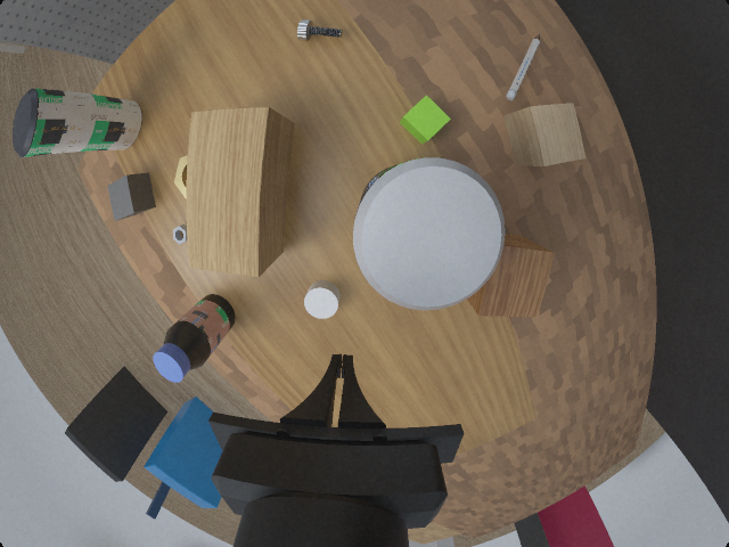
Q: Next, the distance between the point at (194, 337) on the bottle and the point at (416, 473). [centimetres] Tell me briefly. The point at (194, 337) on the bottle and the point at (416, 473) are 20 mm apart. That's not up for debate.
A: Roughly 19.9 centimeters. The 20 mm figure must have the wrong number or unit.
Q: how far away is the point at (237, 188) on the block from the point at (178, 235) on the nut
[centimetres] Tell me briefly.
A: Somewhere around 12.5 centimeters.
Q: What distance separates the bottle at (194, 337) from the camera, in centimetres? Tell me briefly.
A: Estimated at 19.5 centimeters.
